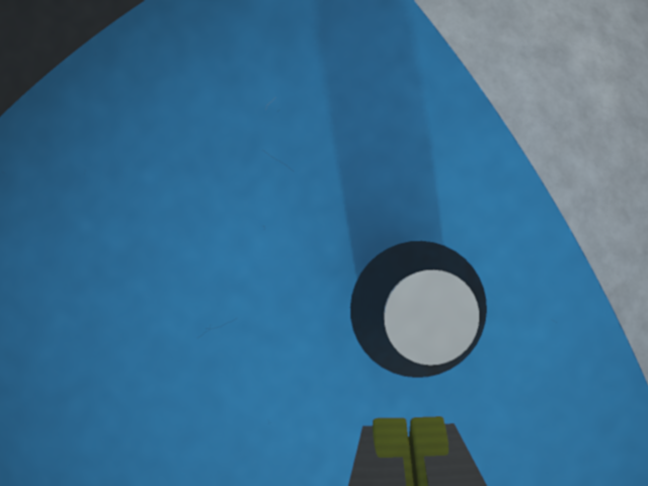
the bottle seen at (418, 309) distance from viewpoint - 5 in
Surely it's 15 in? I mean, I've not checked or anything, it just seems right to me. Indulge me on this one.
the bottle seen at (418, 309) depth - 5 in
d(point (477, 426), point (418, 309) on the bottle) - 7 in
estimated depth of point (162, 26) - 13 in
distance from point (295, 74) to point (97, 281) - 9 in
